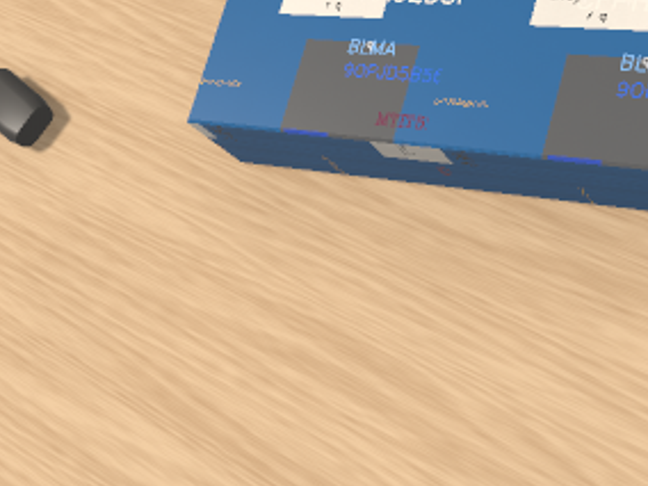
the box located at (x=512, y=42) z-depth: 27.1 cm
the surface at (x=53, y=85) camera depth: 39.2 cm
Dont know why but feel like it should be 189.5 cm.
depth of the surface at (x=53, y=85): 39.2 cm
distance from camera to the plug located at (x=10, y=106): 38.4 cm
